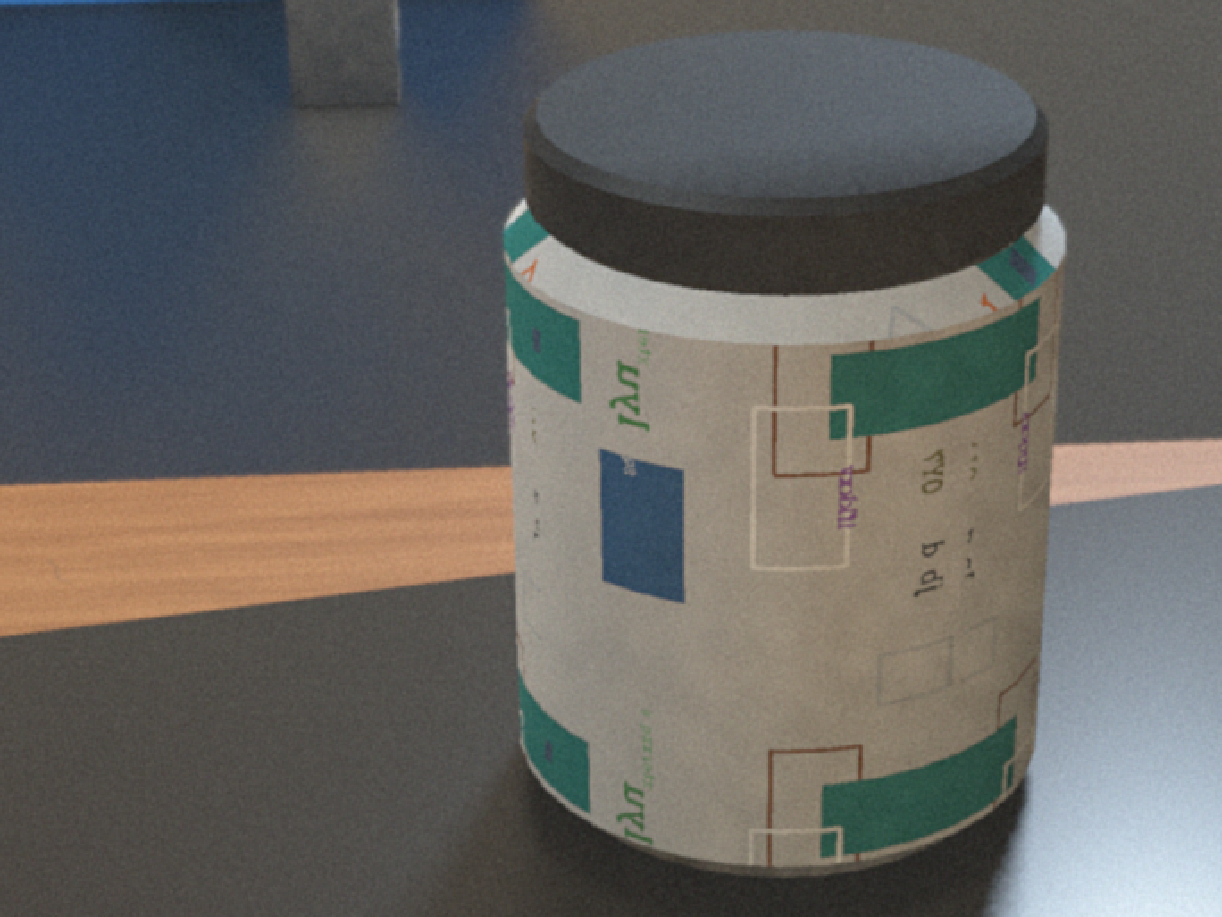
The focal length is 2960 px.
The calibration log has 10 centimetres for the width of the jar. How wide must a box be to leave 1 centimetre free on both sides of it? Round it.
It works out to 12 centimetres.
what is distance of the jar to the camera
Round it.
It's 51 centimetres away.
